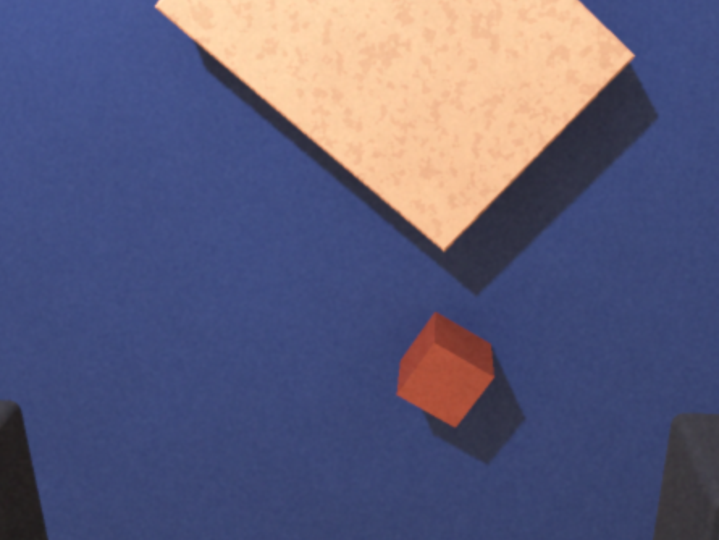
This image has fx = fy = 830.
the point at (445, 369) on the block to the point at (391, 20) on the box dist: 107 millimetres
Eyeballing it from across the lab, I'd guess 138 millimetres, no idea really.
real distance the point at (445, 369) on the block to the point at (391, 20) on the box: 107 millimetres
